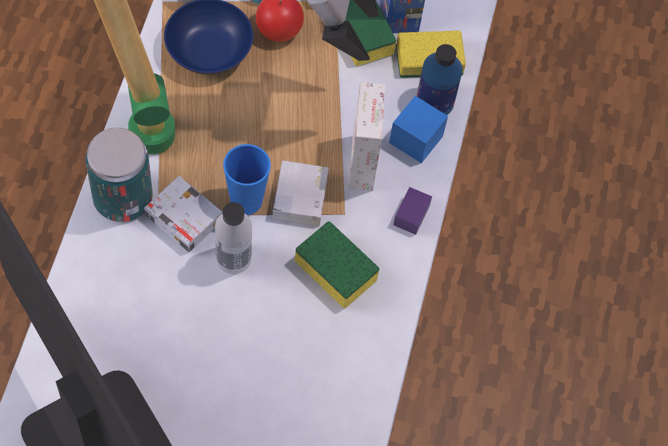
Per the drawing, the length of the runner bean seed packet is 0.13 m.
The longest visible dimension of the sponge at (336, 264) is 0.11 m.
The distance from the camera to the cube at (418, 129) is 2.16 m.
